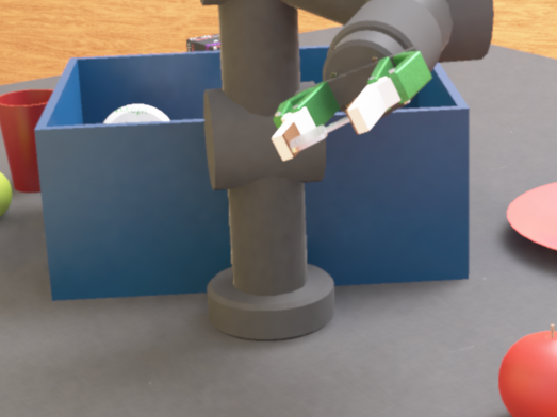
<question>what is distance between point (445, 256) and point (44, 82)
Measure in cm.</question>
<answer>103.4 centimeters</answer>
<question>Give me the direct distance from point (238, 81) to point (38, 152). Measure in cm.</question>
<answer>22.4 centimeters</answer>
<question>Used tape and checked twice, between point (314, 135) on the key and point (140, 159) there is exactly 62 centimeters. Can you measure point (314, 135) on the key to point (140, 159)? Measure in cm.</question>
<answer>62 centimeters</answer>
